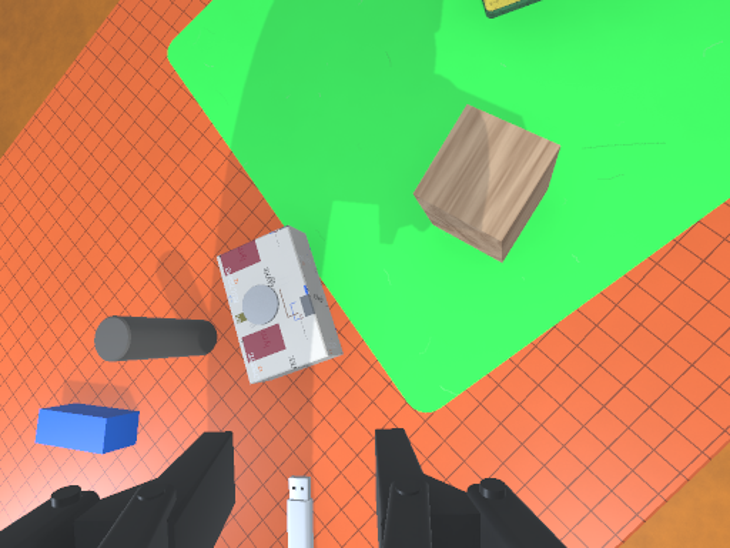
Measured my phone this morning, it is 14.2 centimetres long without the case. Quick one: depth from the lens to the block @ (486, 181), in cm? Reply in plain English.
The block @ (486, 181) is at a depth of 20 centimetres.
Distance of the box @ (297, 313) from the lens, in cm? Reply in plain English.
The depth of the box @ (297, 313) is 25.8 centimetres.
